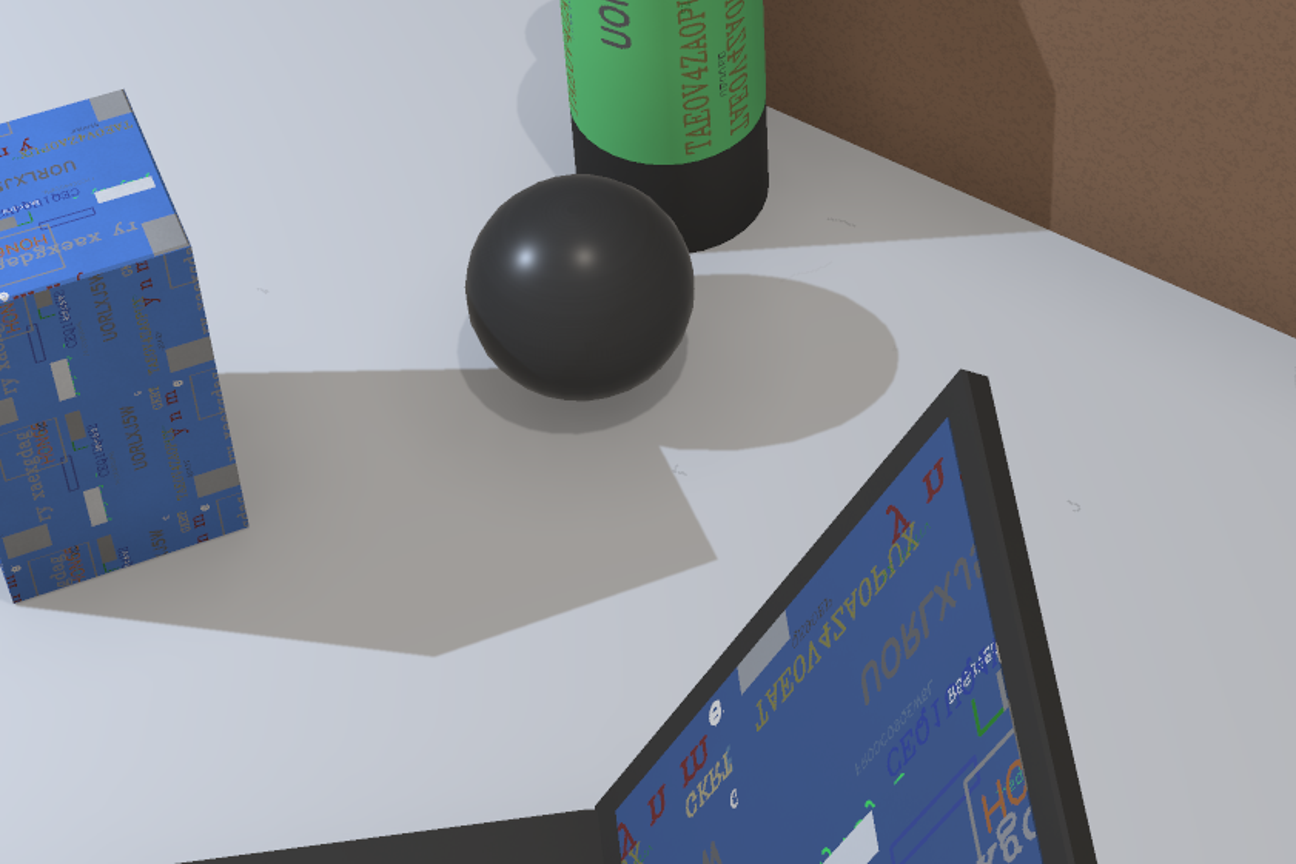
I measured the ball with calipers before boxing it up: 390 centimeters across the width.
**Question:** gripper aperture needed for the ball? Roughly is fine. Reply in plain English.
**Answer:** Roughly 7 centimeters. The 390 centimeters figure must have the wrong number or unit.

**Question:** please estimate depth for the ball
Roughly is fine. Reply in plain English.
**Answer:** I'd estimate 103 centimeters.

